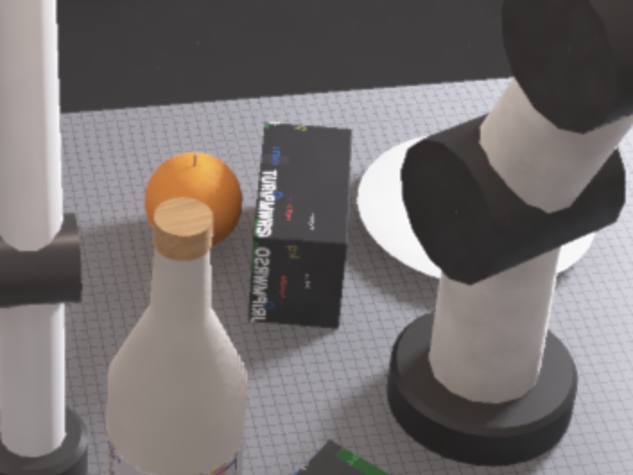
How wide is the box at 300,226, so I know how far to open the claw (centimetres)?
6.1 cm
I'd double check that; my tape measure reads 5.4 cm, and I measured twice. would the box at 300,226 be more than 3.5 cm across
yes
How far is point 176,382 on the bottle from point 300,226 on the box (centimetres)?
28.7 cm
